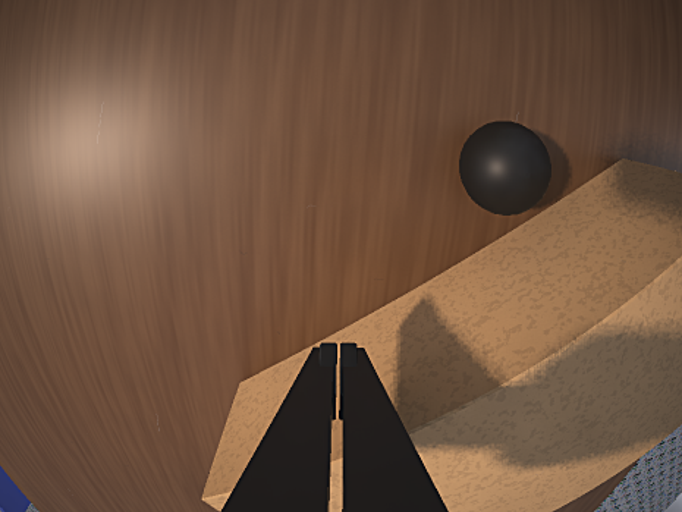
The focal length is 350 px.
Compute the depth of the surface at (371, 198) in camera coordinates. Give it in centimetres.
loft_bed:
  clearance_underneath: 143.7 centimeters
Around 15.7 centimeters
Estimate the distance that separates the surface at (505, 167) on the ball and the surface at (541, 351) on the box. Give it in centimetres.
Around 6.5 centimeters
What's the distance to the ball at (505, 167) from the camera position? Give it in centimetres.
Around 11.5 centimeters
